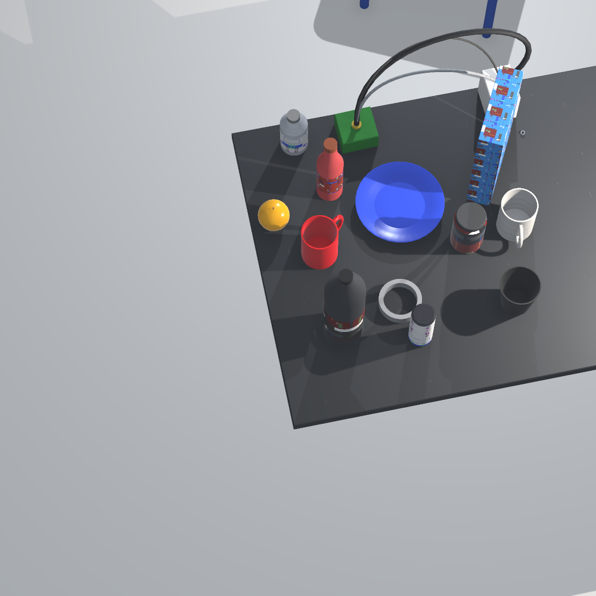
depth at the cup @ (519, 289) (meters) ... 3.86
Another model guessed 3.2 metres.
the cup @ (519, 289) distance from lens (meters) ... 3.86
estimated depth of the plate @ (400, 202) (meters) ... 3.95
